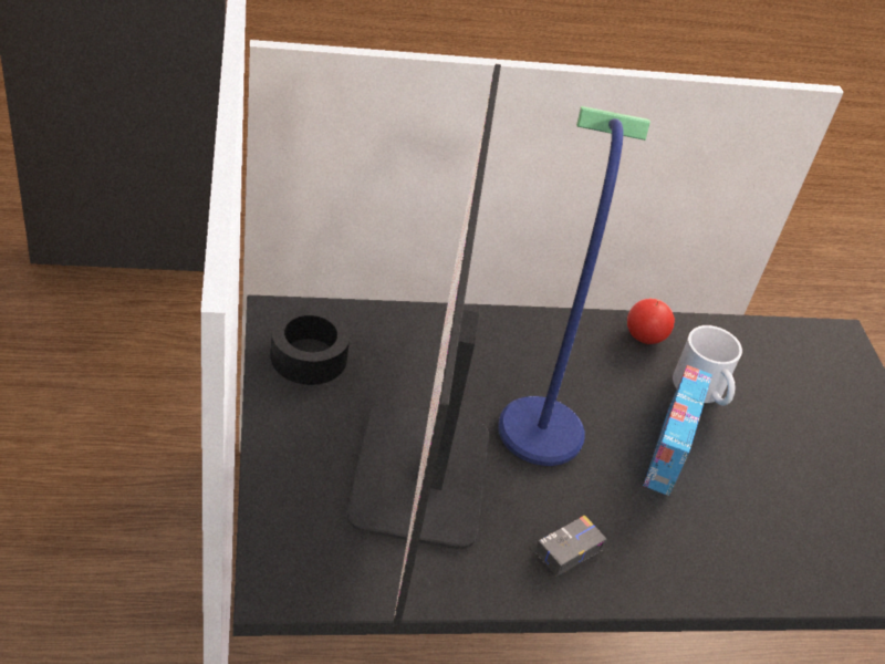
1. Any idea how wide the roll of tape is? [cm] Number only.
11
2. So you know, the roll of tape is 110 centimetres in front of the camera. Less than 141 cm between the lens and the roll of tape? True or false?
true
